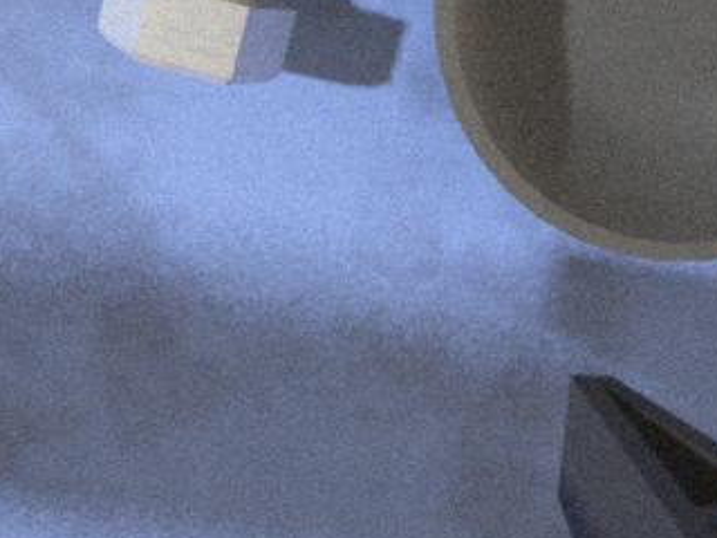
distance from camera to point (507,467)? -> It's about 8.2 inches away.
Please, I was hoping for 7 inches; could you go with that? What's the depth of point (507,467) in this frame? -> About 8.2 inches from the camera.
